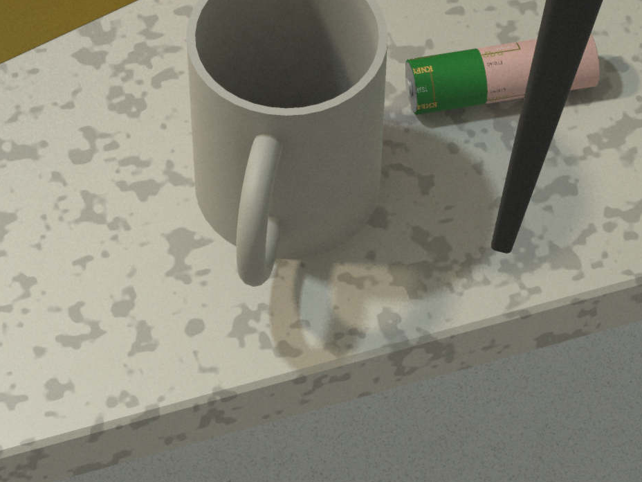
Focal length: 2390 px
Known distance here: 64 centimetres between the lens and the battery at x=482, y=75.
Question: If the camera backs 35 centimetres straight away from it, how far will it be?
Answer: 99 centimetres

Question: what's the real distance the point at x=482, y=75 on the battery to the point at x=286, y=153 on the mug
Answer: 7.9 centimetres

